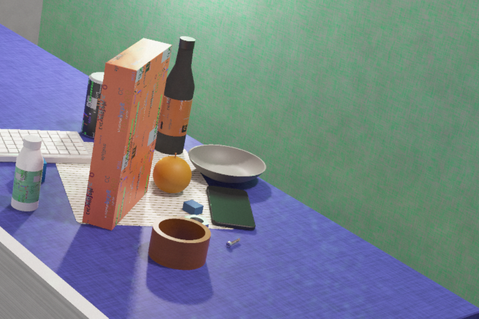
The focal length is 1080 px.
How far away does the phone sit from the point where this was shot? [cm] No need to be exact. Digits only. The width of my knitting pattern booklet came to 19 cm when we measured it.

192

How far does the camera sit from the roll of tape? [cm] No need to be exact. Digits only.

167

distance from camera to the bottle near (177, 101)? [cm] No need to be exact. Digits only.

209

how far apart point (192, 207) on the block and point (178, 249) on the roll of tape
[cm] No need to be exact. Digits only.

21

